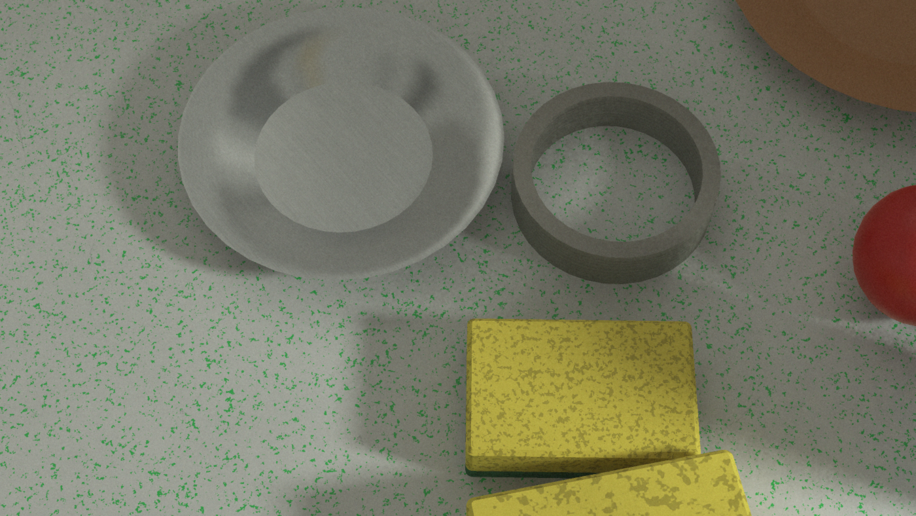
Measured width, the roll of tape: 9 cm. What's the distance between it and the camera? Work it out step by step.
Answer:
True size ≈ 9.0 cm (from the question)
Opposite edges: (513, 164), (715, 202)
Size in the image = √((715 - 513)² + (202 - 164)²) = 206 px
Focal length ≈ 1430 px
Distance from the camera = focal length · true size / size in the image = 1430 · 9.0 / 206 = 62.5 cm
